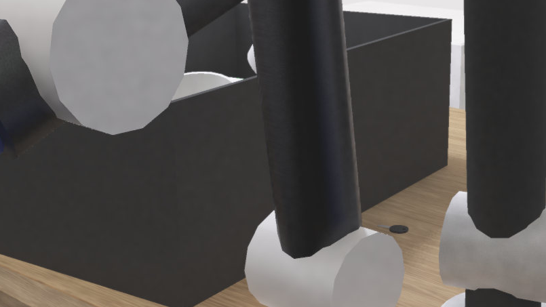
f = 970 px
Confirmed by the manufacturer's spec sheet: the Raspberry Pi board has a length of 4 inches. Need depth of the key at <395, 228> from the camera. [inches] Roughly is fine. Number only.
47
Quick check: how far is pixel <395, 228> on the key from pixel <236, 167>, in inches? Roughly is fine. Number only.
11
